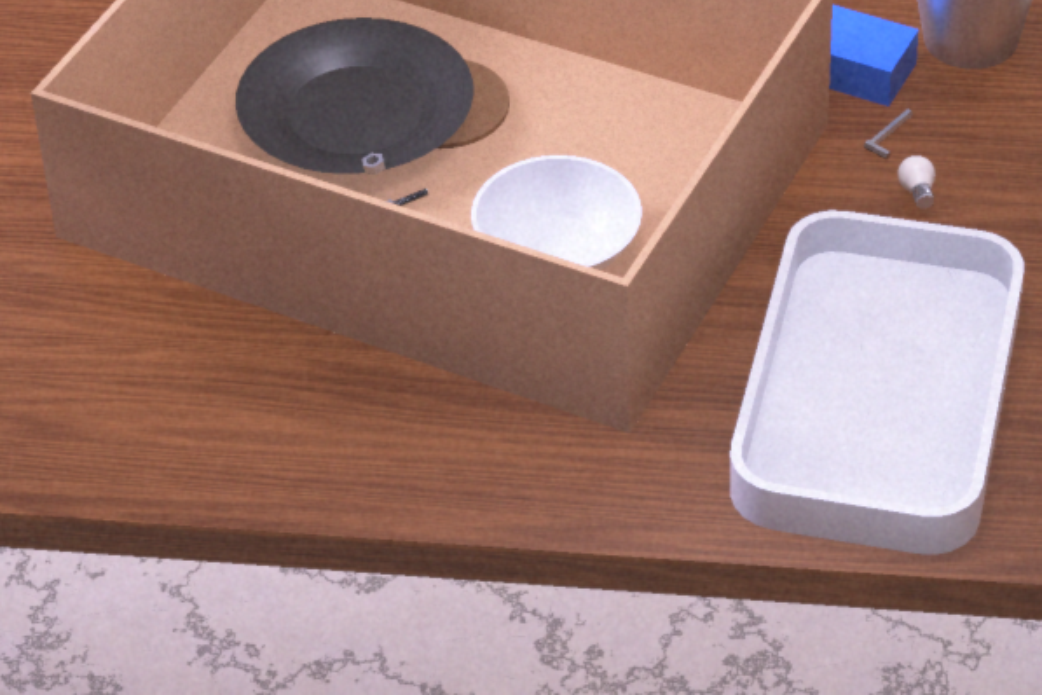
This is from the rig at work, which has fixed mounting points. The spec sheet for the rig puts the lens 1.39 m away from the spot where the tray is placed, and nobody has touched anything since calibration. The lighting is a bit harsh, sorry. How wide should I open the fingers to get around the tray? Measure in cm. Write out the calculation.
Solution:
Distance from the camera = 139.0 cm, as given
Opposite edges: (757, 357), (1000, 403)
Size in the image = sqrt((1000 - 757)^2 + (403 - 357)^2) = 247 px
Focal length ≈ 3250 px
Real size = distance from the camera * size in the image / focal length = 139.0 * 247 / 3250 = 10.6 cm
